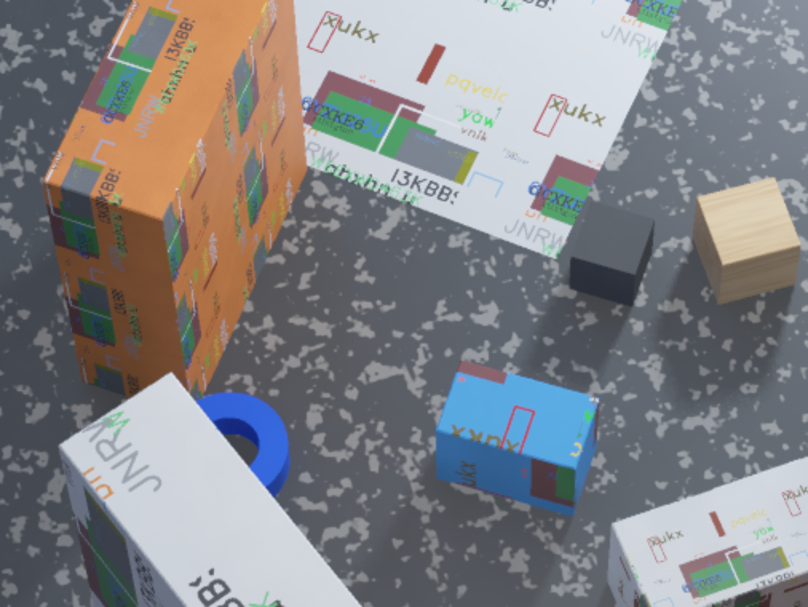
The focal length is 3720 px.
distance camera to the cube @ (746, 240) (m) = 1.9
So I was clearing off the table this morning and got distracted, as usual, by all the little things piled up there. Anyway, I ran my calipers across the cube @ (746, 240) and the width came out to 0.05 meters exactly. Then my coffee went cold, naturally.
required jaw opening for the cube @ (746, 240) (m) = 0.05
